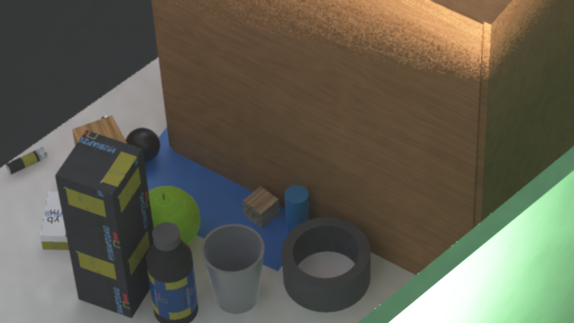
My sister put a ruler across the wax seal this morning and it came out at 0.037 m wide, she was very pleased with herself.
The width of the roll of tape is 0.1 m.
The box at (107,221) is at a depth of 2.3 m.
